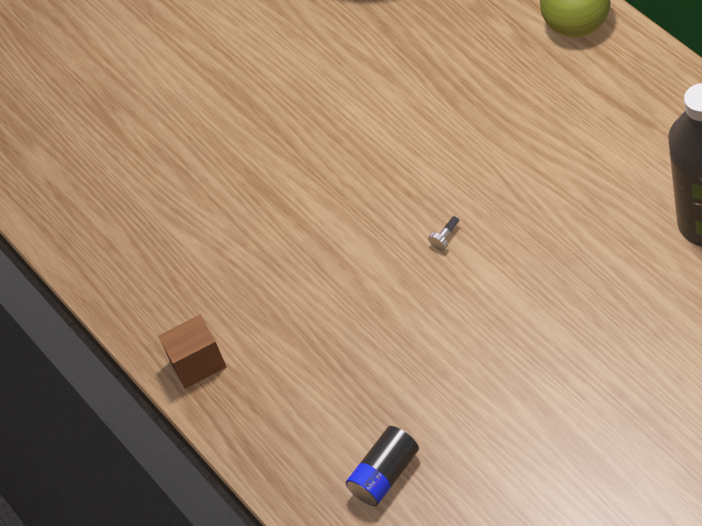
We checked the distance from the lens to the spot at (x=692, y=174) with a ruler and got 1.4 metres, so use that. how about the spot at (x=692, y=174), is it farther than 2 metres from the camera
nope
